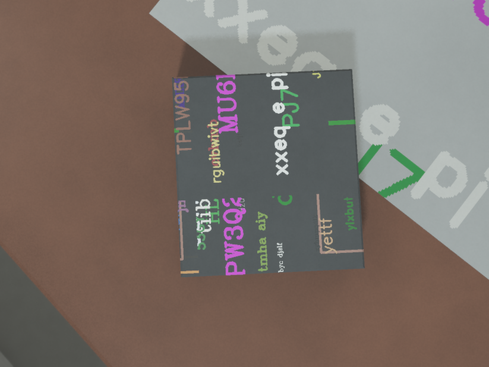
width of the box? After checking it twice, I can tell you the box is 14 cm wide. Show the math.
Actual size: about 14.0 cm, as given
So the width is 14.0 cm.
